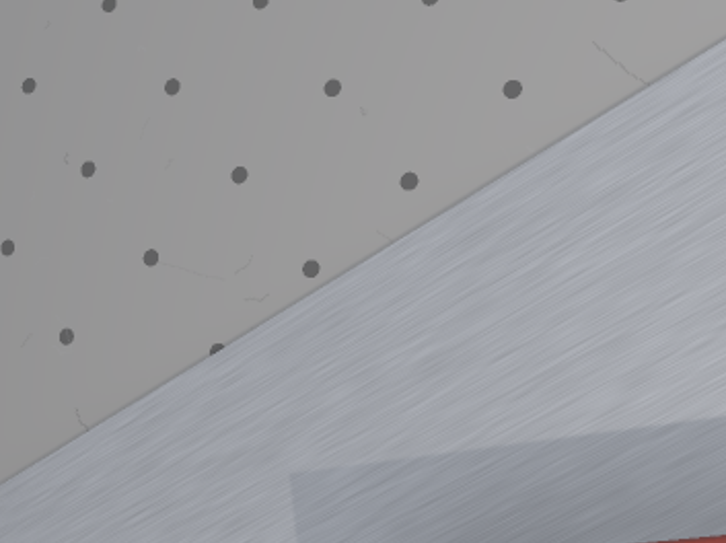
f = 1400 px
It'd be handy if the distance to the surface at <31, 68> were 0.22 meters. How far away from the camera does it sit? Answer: 0.51 meters
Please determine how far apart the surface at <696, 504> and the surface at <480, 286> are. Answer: 0.09 meters
